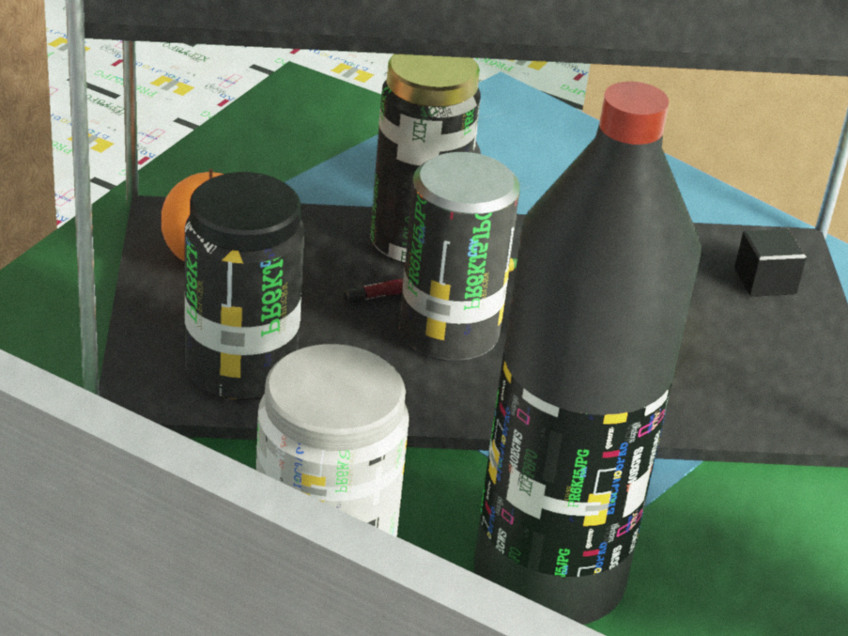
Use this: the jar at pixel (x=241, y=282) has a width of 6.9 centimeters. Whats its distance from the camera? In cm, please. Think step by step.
Physical size = 6.9 cm (given)
Edges: (185, 286), (300, 286)
Apparent size = 300 - 185 = 115 px
Focal length: about 1780 px
Depth = focal length * physical size / apparent size = 1780 * 6.9 / 115 = 106.8 cm
